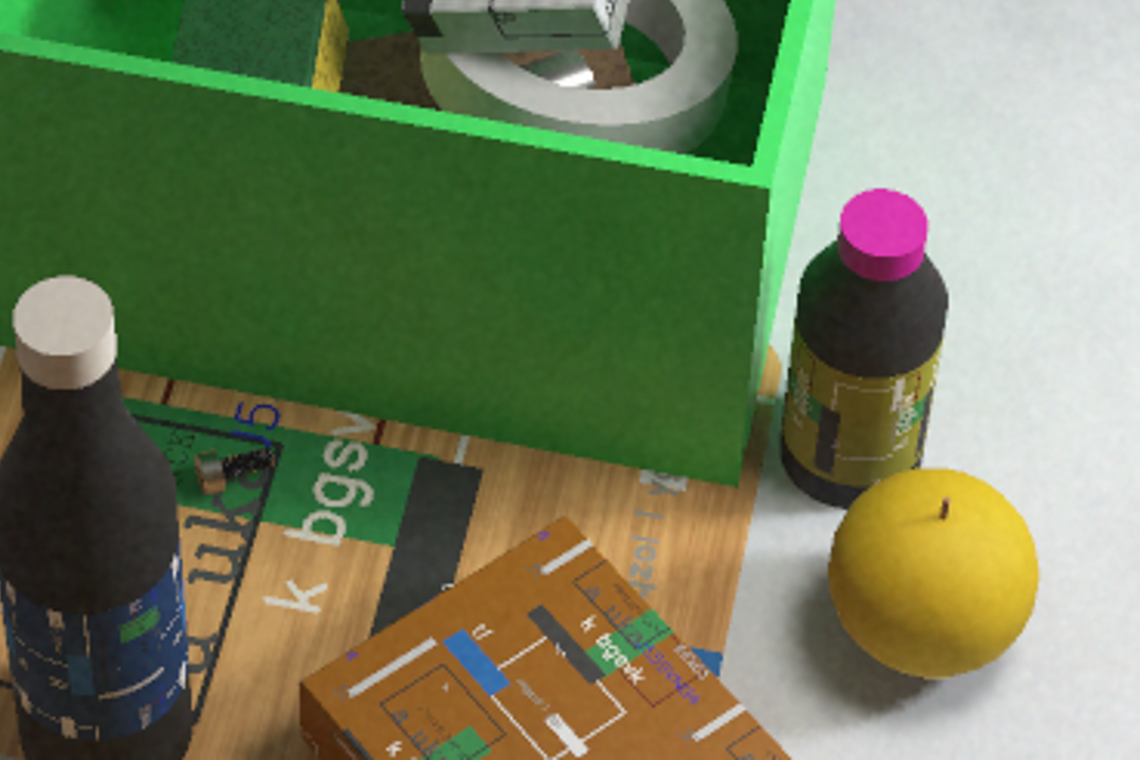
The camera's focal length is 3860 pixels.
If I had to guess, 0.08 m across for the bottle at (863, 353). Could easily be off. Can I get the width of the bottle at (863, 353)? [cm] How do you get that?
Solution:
Distance ≈ 134.2 cm
Opposite edges: (792, 340), (936, 358)
Size in pixels = sqrt((936 - 792)^2 + (358 - 340)^2) = 145 px
True size = distance * size in pixels / focal length = 134.2 * 145 / 3860 = 5.0 cm
